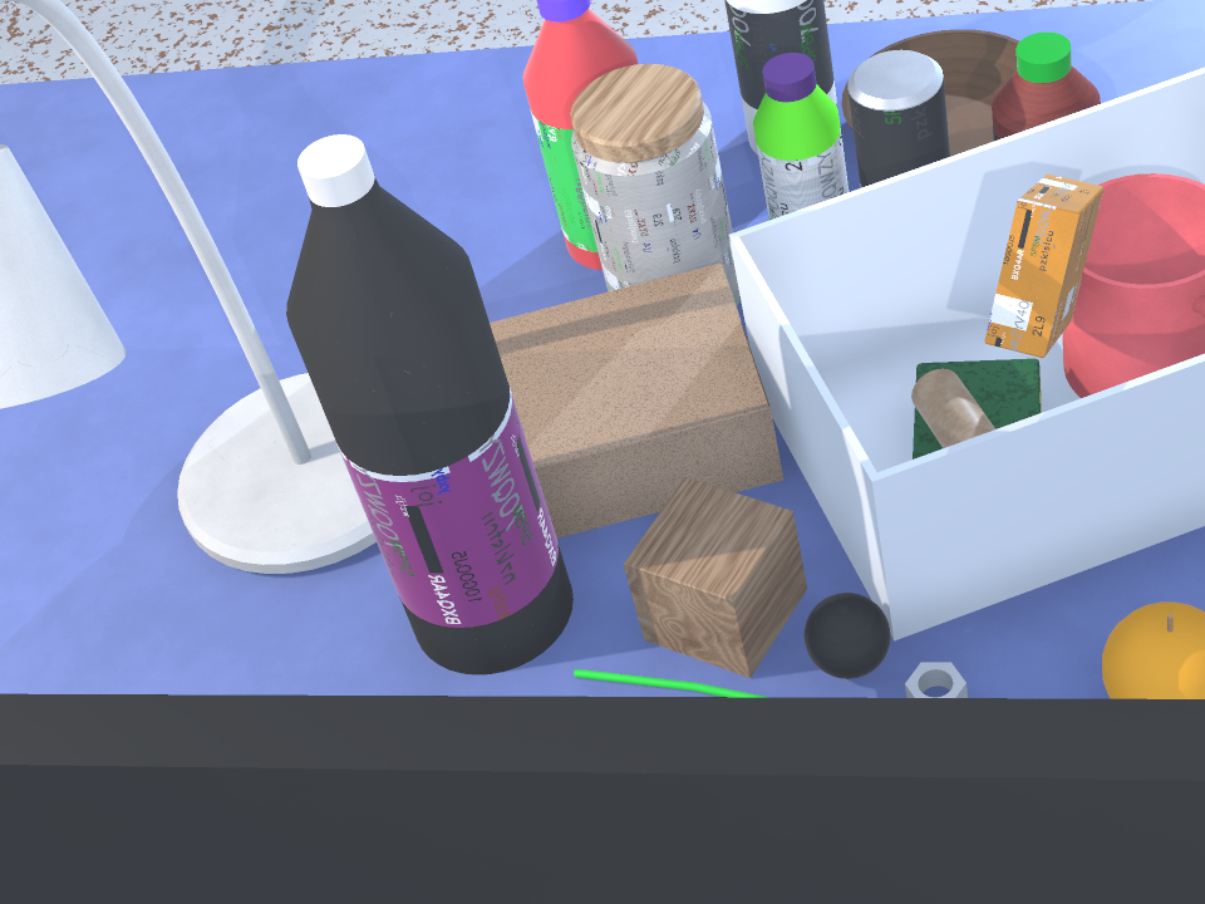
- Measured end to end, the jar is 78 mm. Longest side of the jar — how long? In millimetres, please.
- 78 mm
